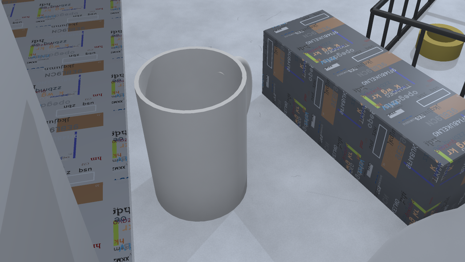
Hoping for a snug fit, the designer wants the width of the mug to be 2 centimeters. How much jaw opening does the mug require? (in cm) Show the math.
Depth ≈ 33.9 cm
Edges: (145, 143), (246, 123)
Span in pixels = √((246 - 145)² + (143 - 123)²) = 103 px
Focal length ≈ 480 px
Physical span = depth × span in pixels / focal length = 33.9 × 103 / 480 = 7.3 cm
